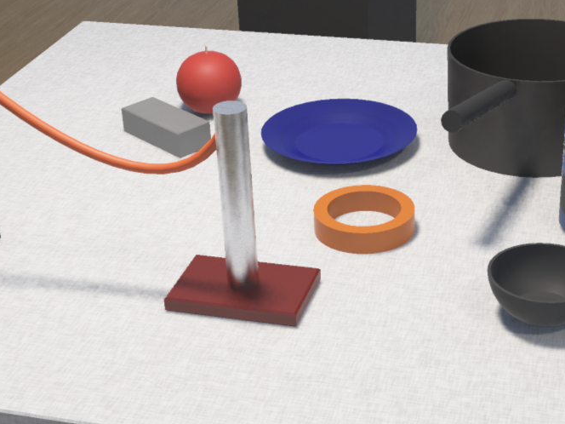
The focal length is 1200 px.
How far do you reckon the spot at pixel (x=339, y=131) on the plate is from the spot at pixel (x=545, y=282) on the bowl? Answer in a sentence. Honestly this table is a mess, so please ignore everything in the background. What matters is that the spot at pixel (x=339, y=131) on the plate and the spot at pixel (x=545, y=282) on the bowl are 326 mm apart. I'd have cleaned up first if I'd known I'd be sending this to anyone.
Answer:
I'll go with the given 326 mm.
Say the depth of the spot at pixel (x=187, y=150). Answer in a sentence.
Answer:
The depth is 1123 mm.
